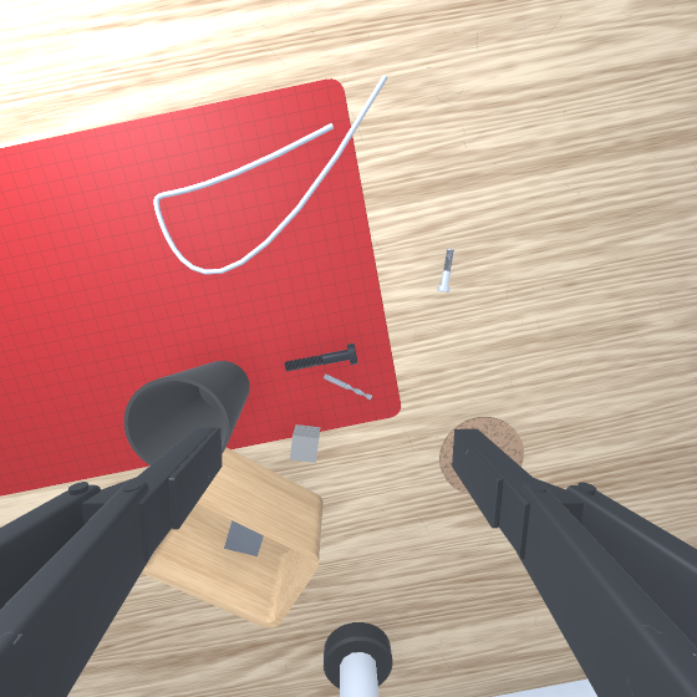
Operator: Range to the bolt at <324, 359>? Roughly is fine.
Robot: Measured from the camera, the bolt at <324, 359> is 35 cm away.
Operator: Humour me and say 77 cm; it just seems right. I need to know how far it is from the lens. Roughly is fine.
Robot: Seen from the camera, the bolt at <324, 359> lies at a depth of 35 cm.
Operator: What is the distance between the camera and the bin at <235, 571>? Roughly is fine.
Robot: The distance between the lens and the bin at <235, 571> is 36 cm.
